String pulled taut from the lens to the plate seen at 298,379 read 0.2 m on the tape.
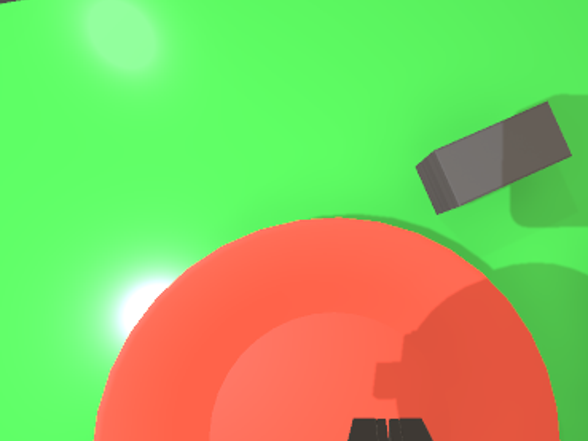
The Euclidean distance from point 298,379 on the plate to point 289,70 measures 0.14 m.
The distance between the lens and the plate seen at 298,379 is 0.2 m.
